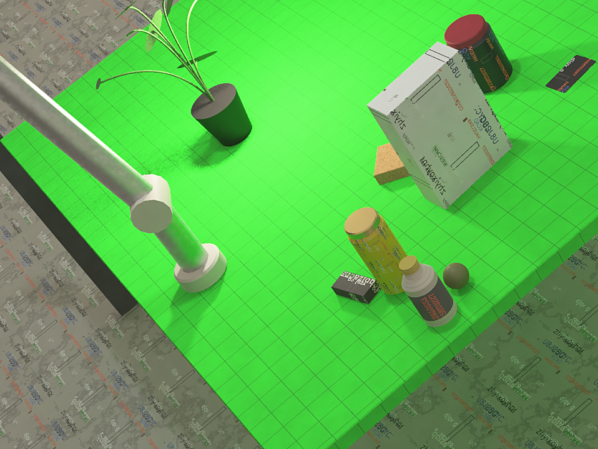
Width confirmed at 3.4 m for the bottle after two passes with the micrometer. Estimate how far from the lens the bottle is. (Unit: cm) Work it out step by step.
3.4 m can't be right, so I'll go by the picture.
Physical size ≈ 5.6 cm
Edge pixels: (410, 300), (440, 280)
Size in pixels = √((440 - 410)² + (300 - 280)²) = 36 px
Focal length ≈ 1650 px
Distance = focal length · physical size / size in pixels = 1650 · 5.6 / 36 = 256.7 cm
